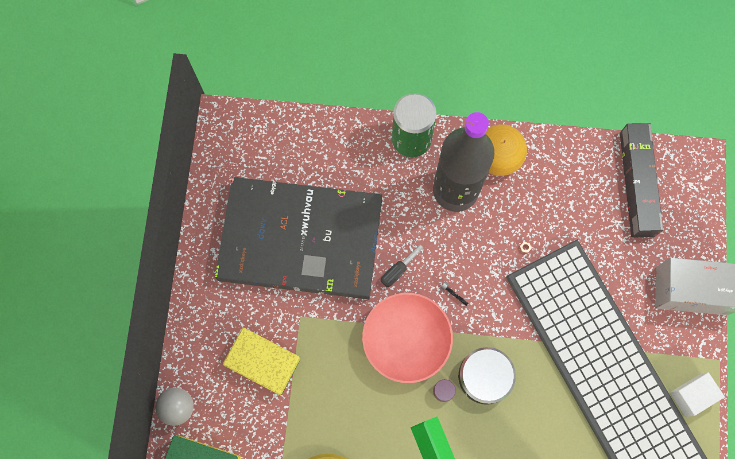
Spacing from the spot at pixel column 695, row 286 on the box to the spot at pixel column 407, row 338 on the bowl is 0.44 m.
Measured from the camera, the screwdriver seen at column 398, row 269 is 1.38 m away.
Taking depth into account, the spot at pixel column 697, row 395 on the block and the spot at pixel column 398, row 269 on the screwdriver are 0.48 m apart.
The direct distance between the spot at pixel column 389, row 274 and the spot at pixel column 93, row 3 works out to 1.38 m.
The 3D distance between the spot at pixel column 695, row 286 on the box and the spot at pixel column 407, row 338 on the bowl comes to 0.44 m.
